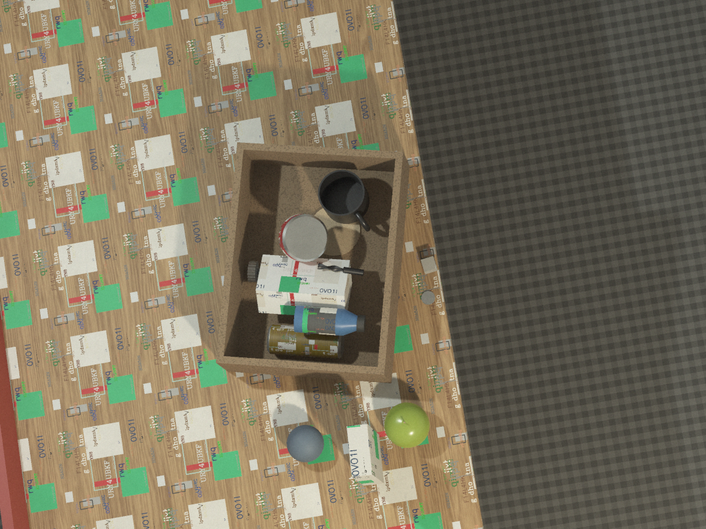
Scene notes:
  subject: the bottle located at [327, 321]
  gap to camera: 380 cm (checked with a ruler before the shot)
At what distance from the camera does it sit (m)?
The camera is separated from the bottle located at [327, 321] by 3.8 metres.
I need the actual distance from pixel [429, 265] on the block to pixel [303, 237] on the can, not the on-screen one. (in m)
A string stretched from pixel [429, 265] on the block to pixel [303, 237] on the can would measure 0.22 metres.
